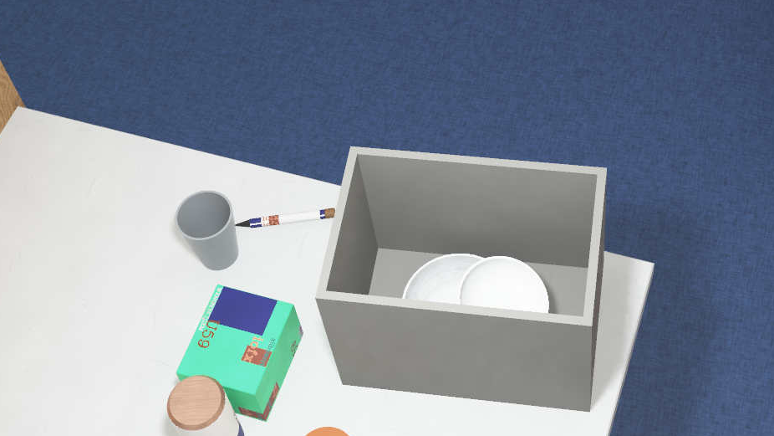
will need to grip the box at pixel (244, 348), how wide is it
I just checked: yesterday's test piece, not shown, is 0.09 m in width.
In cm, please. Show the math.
Depth ~ 162.7 cm
Endpoints: (195, 329), (288, 369)
Size in pixels = sqrt((288 - 195)**2 + (369 - 329)**2) = 101 px
Focal length ~ 1360 px
Actual size = depth * size in pixels / focal length = 162.7 * 101 / 1360 = 12.1 cm
